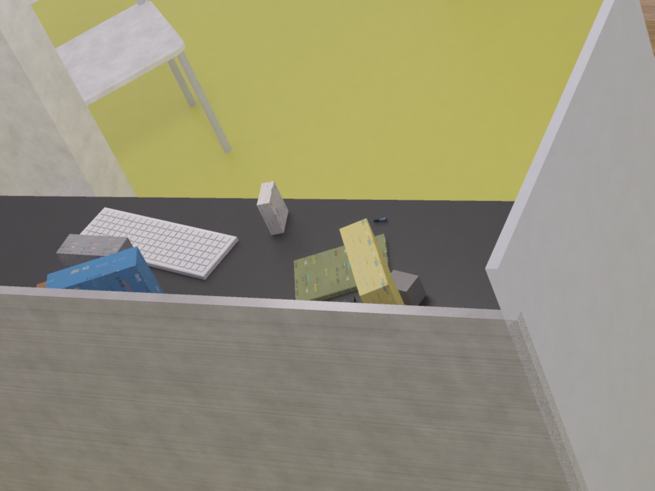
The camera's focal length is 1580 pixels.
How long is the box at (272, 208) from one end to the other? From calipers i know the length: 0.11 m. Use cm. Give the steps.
Actual size ≈ 11.0 cm (given)
Answer: 11.0 cm
